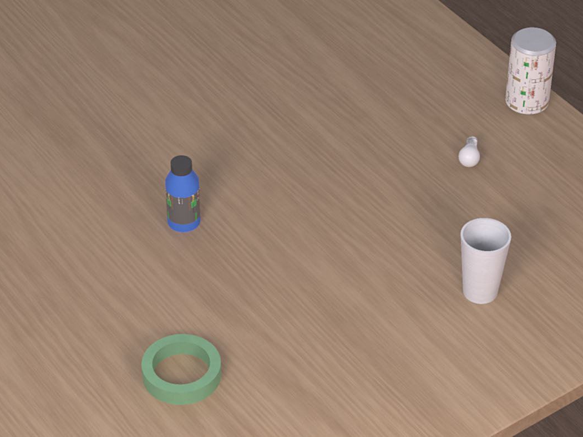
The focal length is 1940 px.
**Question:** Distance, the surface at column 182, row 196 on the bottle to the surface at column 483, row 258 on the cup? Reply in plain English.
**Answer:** Going straight from the surface at column 182, row 196 on the bottle to the surface at column 483, row 258 on the cup covers 0.43 metres.

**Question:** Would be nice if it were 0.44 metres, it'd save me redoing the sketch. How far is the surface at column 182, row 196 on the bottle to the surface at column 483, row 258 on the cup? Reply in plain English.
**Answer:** The segment joining the surface at column 182, row 196 on the bottle and the surface at column 483, row 258 on the cup has a length of 0.43 metres.

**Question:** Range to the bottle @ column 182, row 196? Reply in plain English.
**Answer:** The camera is separated from the bottle @ column 182, row 196 by 2.71 metres.

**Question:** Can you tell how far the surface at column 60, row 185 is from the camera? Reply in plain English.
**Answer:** The surface at column 60, row 185 is at a depth of 2.83 metres.

